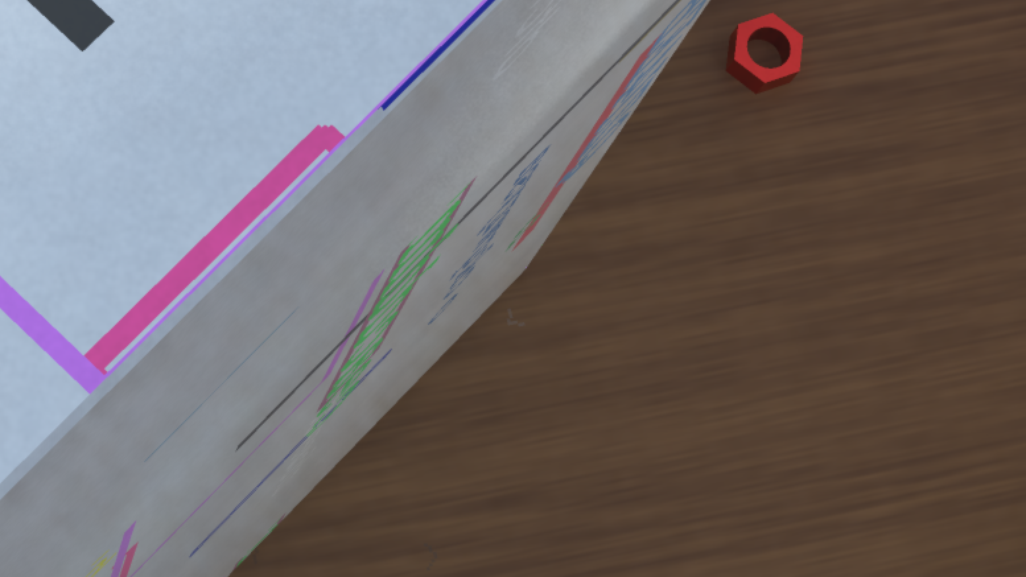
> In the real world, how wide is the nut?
14 mm.
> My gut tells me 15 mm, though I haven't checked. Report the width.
14 mm.
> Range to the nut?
568 mm.
